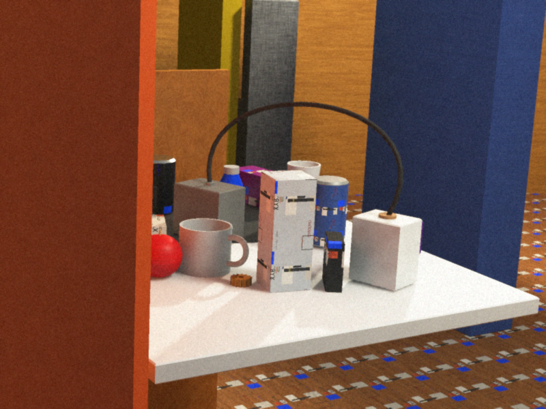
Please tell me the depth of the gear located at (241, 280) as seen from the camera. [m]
roughly 1.63 m
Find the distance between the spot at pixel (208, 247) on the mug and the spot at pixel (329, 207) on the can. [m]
roughly 0.28 m
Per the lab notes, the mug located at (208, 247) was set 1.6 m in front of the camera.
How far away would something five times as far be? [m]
8 m
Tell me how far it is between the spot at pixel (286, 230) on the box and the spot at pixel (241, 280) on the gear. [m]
roughly 0.11 m
